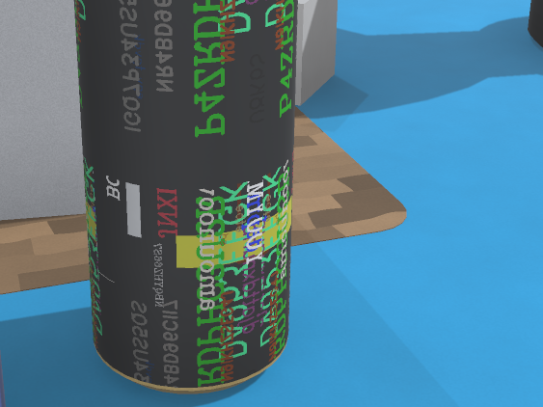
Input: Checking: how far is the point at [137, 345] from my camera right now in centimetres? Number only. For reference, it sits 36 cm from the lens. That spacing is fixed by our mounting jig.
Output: 36
